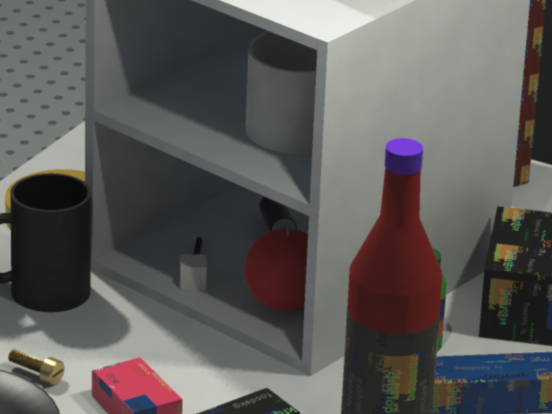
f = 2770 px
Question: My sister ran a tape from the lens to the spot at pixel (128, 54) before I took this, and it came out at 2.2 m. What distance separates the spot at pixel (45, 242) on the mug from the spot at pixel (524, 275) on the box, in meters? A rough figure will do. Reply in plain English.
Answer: I get 0.4 m.

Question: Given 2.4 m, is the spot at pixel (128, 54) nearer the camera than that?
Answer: yes

